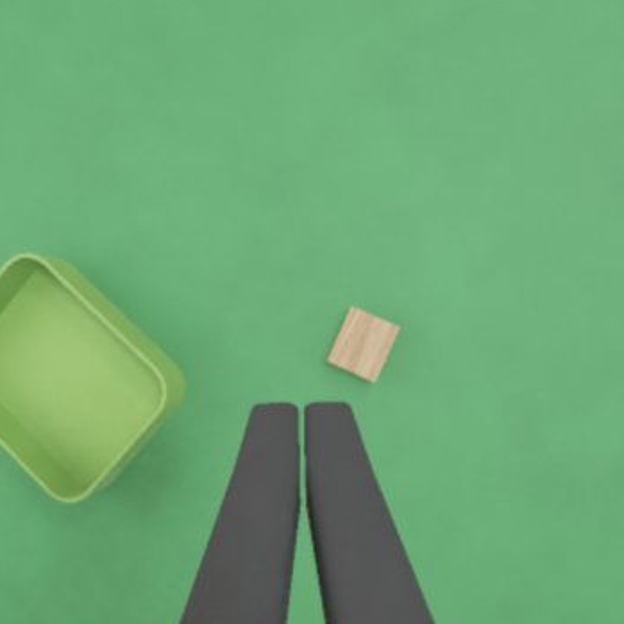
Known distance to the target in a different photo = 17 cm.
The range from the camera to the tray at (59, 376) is 38 cm.
